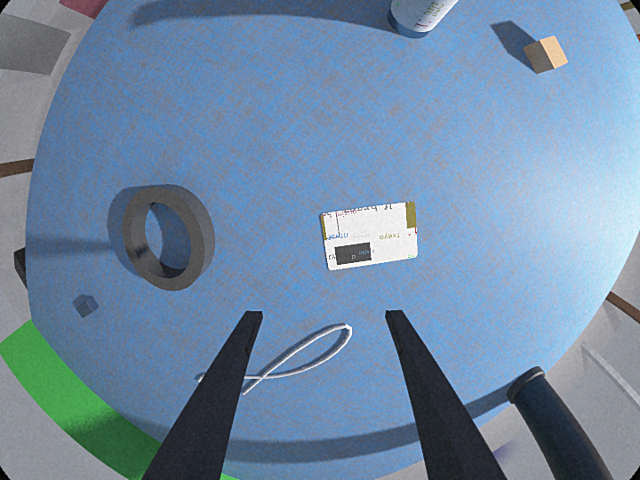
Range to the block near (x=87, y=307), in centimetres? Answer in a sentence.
Relative to the camera, the block near (x=87, y=307) sits at a depth of 23.6 cm.
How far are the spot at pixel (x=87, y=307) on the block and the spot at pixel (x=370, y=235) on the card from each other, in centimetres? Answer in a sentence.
Measured point to point, the spot at pixel (x=87, y=307) on the block and the spot at pixel (x=370, y=235) on the card are 40.7 cm apart.
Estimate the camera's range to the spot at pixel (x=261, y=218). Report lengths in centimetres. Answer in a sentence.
Relative to the camera, the spot at pixel (x=261, y=218) sits at a depth of 21.3 cm.
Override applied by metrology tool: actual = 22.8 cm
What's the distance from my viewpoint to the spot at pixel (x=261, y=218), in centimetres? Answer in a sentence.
The camera sees the spot at pixel (x=261, y=218) at a depth of 22.8 cm.
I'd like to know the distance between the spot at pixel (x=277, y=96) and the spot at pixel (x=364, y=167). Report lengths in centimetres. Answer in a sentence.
As the crow flies, the spot at pixel (x=277, y=96) to the spot at pixel (x=364, y=167) is 10.4 cm.
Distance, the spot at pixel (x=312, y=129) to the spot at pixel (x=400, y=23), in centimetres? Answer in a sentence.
Measured in 3D, the distance from the spot at pixel (x=312, y=129) to the spot at pixel (x=400, y=23) is 13.8 cm.
